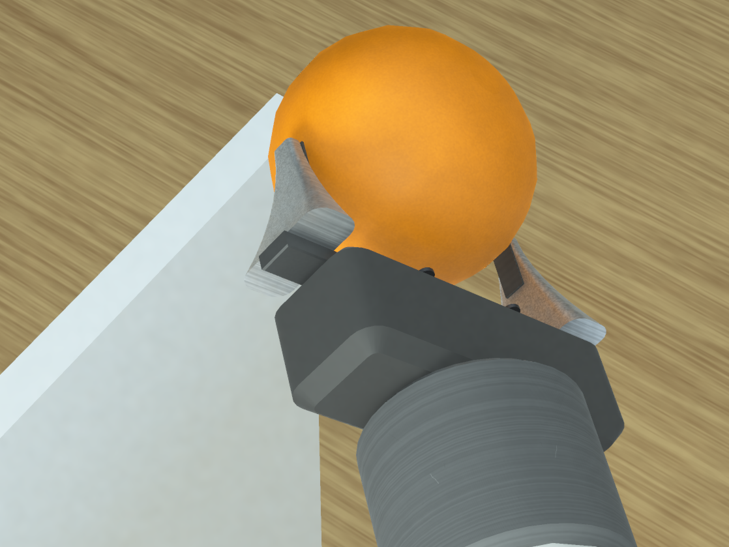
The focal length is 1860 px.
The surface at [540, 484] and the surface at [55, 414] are 35.5 cm apart.
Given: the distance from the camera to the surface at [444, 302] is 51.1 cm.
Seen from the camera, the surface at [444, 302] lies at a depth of 51.1 cm.
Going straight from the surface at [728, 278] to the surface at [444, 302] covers 130.5 cm.
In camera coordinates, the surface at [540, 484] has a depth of 46.4 cm.
